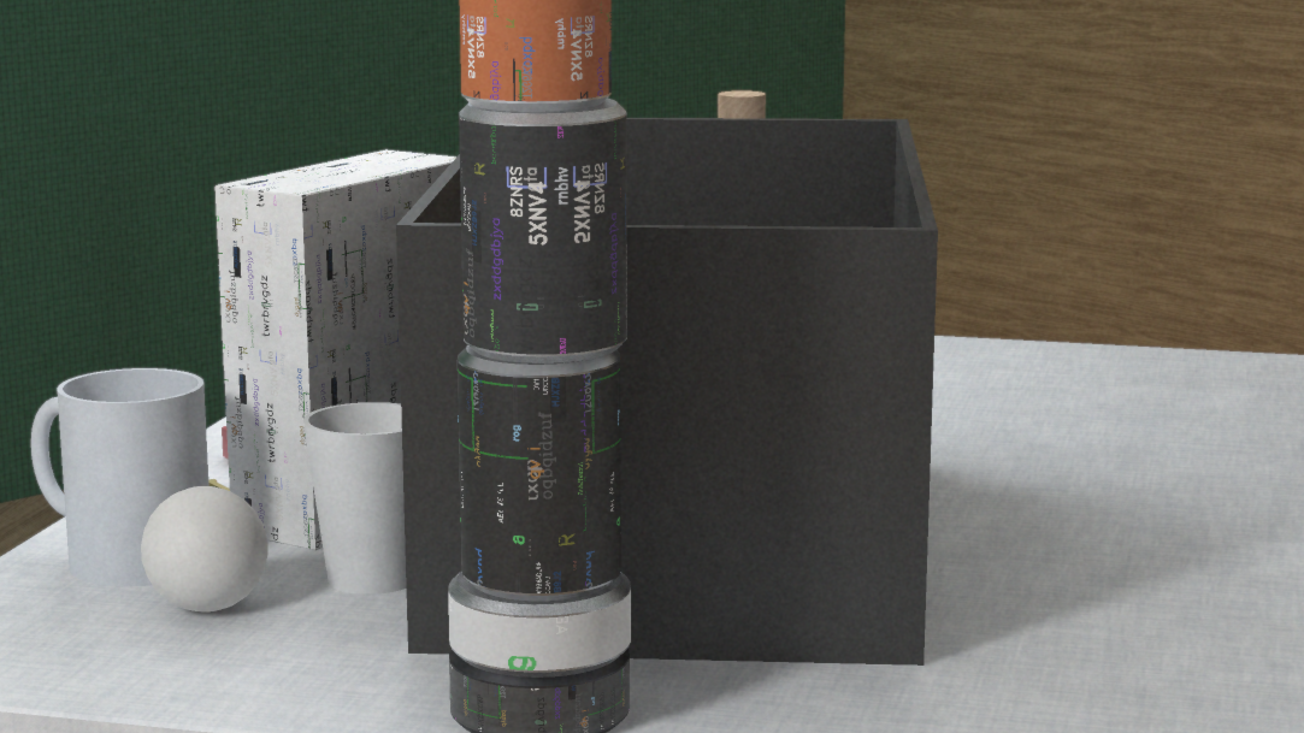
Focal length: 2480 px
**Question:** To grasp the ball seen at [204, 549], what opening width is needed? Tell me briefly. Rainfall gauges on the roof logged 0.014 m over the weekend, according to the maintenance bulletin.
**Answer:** Just about 0.066 m.

